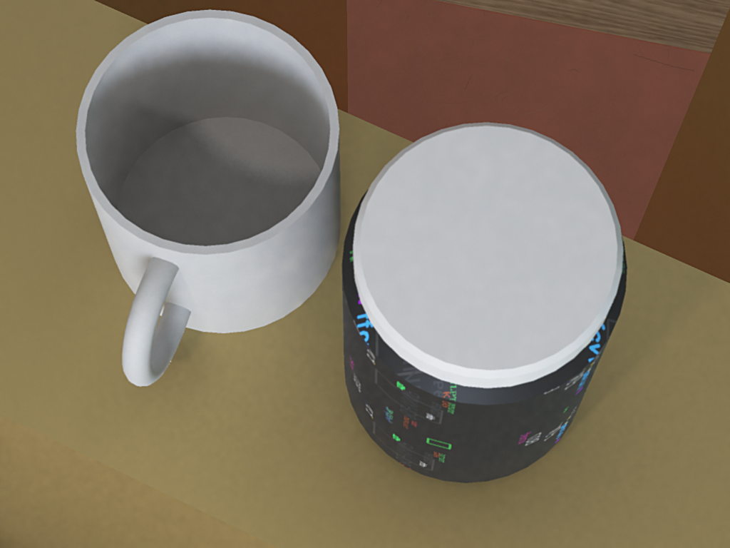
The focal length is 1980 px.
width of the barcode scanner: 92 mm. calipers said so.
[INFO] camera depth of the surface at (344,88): 1360 mm
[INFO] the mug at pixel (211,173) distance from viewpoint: 756 mm
